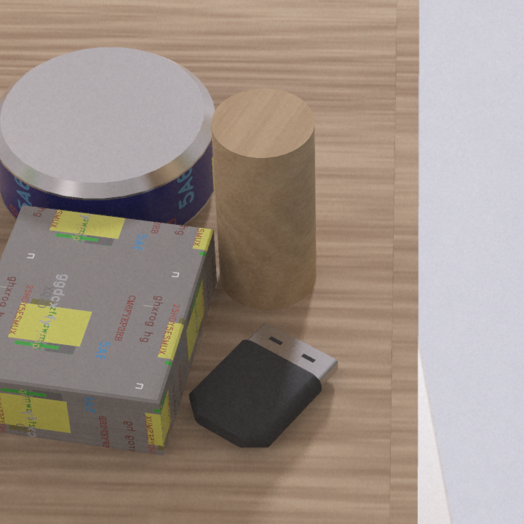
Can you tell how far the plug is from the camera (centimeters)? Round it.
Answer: 74
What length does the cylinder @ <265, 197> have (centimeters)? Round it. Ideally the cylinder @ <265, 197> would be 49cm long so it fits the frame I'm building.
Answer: 8
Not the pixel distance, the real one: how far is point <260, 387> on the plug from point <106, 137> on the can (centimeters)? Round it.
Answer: 12
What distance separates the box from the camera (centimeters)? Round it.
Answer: 73
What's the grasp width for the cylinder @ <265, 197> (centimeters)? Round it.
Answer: 4
